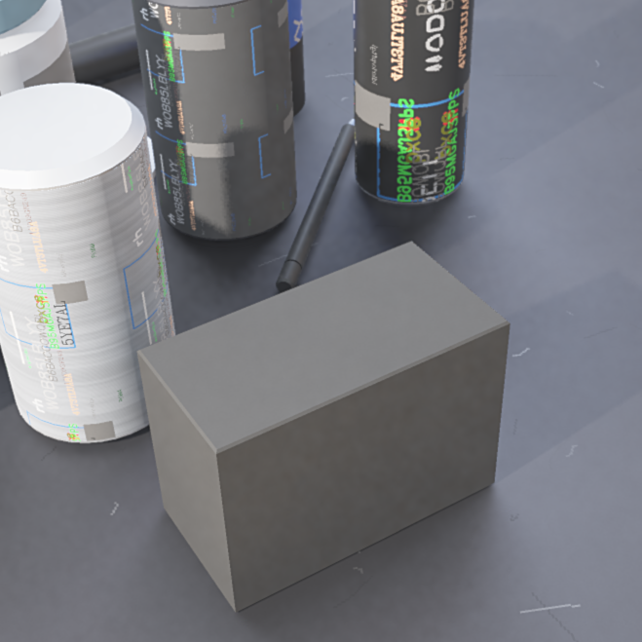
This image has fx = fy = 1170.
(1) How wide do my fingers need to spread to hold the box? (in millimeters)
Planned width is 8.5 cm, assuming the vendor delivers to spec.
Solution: approx. 92 millimeters
